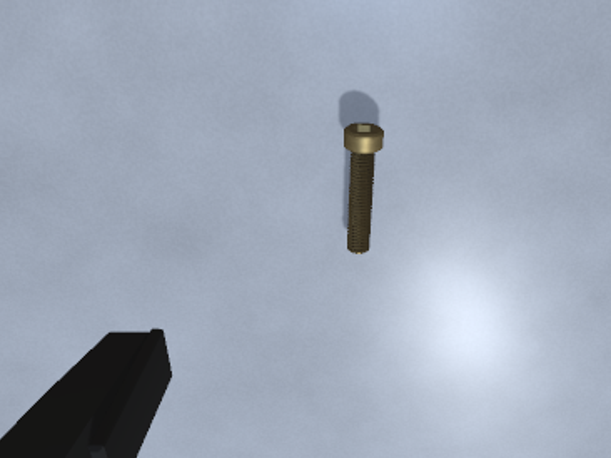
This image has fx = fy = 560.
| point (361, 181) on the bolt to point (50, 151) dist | 0.076 meters. |
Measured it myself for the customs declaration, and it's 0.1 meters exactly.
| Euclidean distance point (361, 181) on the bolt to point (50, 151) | 0.1 meters. |
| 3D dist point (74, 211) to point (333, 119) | 0.094 meters. |
